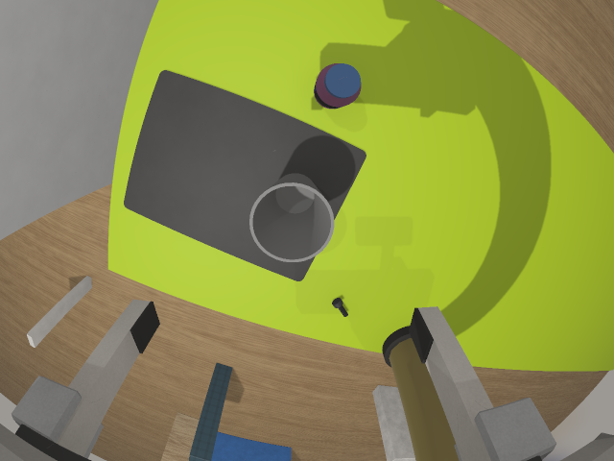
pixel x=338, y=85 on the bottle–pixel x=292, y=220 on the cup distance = 0.17 meters
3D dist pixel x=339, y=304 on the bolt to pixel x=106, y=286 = 1.46 meters
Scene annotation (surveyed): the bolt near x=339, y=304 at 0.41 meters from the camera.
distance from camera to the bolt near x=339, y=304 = 0.41 meters
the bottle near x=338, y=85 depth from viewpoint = 0.22 meters
